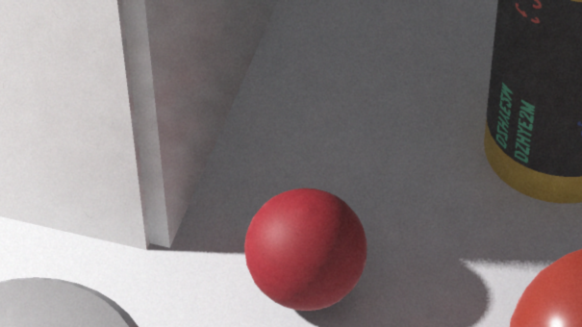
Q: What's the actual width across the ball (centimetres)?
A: about 4.2 cm
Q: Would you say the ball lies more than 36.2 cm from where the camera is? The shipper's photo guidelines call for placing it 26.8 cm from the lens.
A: yes
